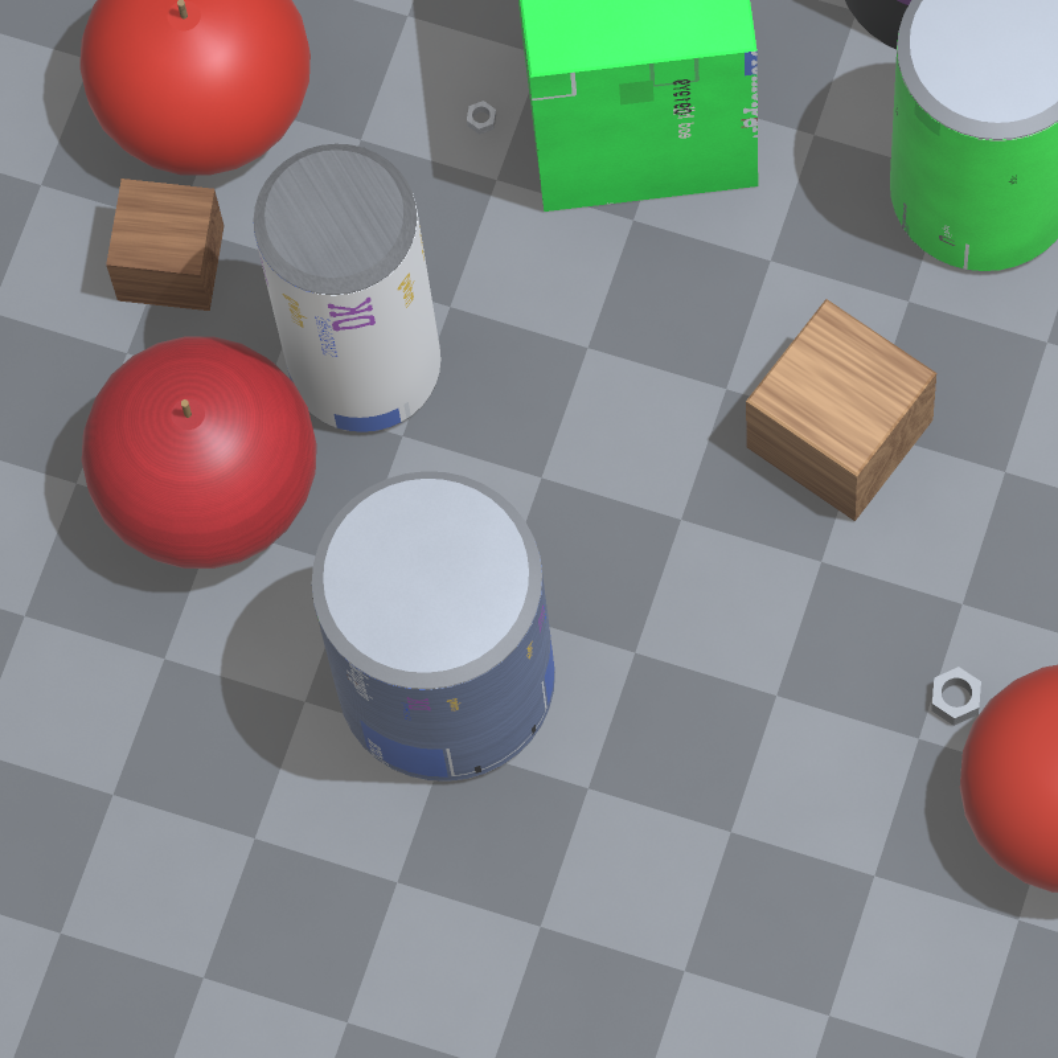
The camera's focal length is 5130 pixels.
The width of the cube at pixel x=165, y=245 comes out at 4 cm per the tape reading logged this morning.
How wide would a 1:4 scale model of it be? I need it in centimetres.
1 cm.

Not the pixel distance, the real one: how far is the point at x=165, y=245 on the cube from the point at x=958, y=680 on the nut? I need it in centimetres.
34 cm.

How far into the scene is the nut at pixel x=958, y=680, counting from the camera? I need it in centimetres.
190 cm.

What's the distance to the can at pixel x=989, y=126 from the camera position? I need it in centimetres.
184 cm.

